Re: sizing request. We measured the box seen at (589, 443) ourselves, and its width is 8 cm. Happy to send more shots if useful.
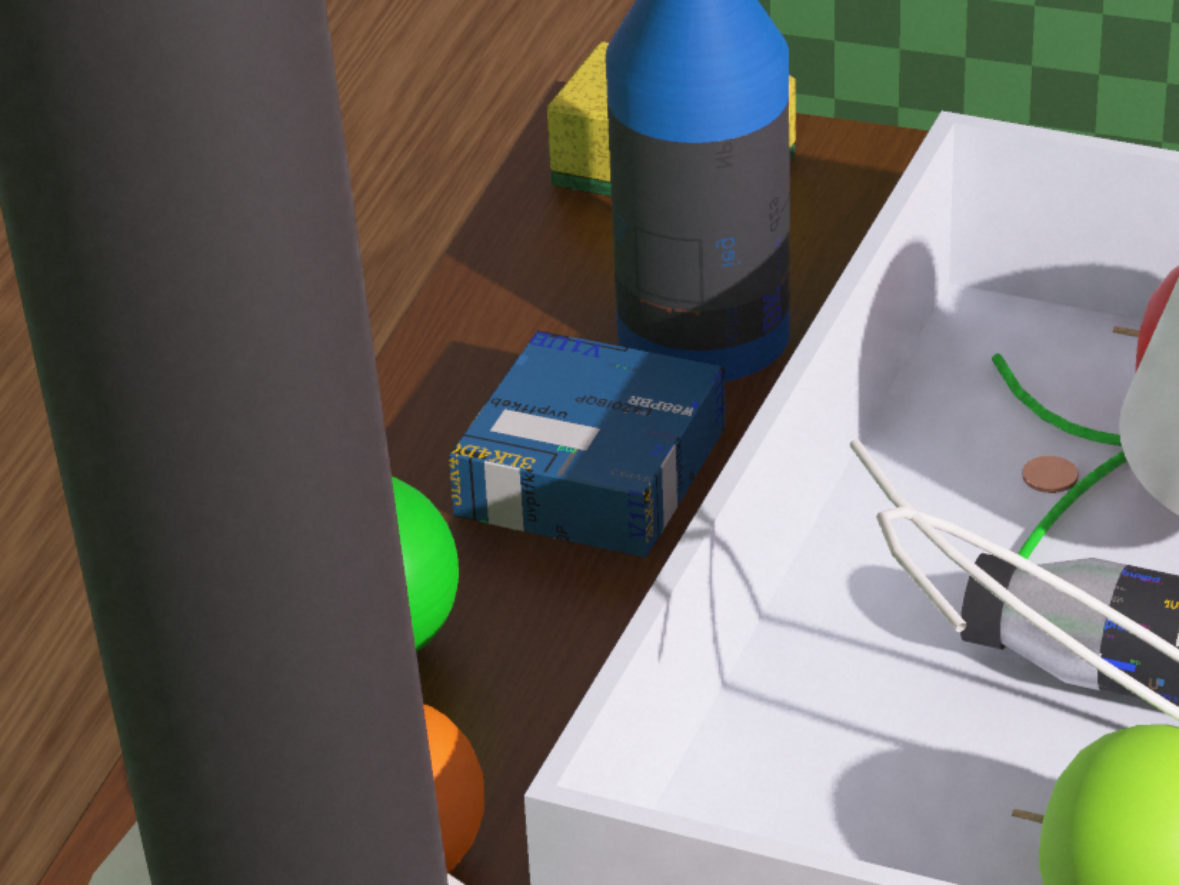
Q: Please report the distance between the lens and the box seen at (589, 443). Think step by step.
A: Actual size = 8.0 cm, as given
Edge pixels: (476, 417), (701, 465)
Size in pixels = √((701 − 476)² + (465 − 417)²) = 230 px
Focal length ≈ 3260 px
Distance = focal length × actual size / size in pixels = 3260 × 8.0 / 230 = 113.4 cm
